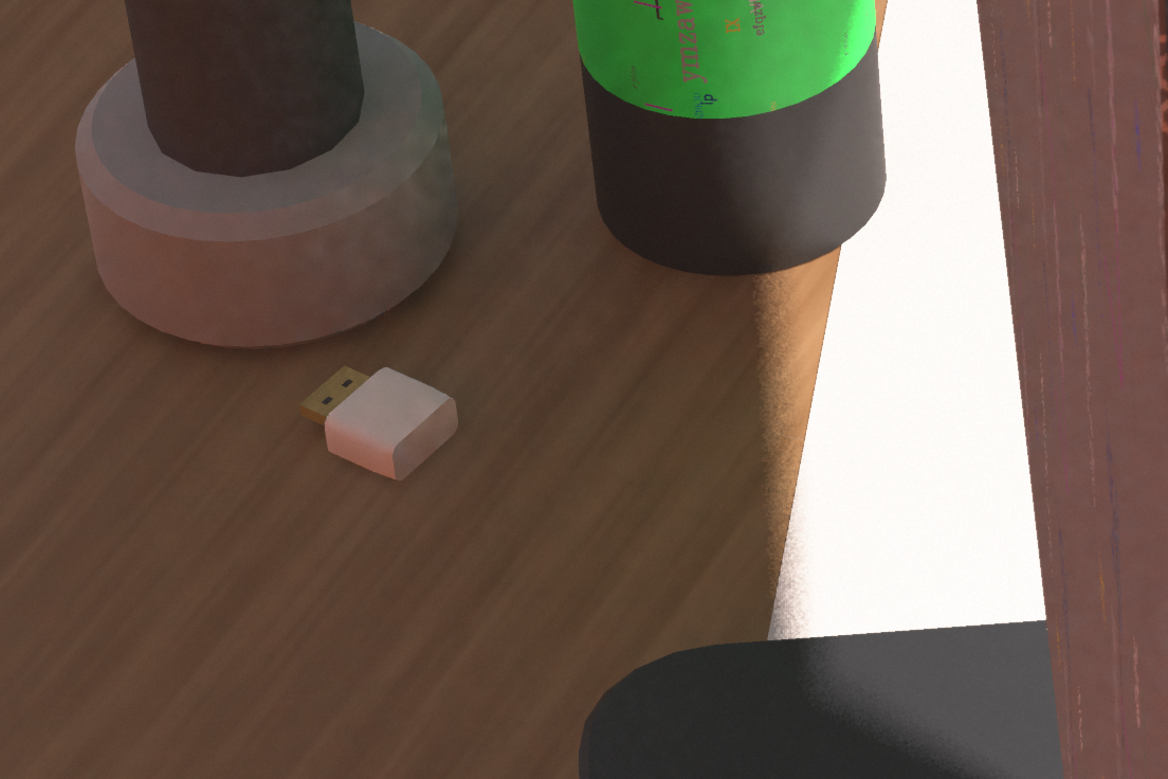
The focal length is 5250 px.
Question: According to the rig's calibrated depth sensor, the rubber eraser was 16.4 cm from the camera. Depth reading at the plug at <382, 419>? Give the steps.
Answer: True size ≈ 2.8 cm
Opposite edges: (316, 390), (439, 446)
Apparent size = √((439 − 316)² + (446 − 390)²) = 135 px
Depth = focal length × true size ÷ apparent size = 5250 × 2.8 ÷ 135 = 108.9 cm
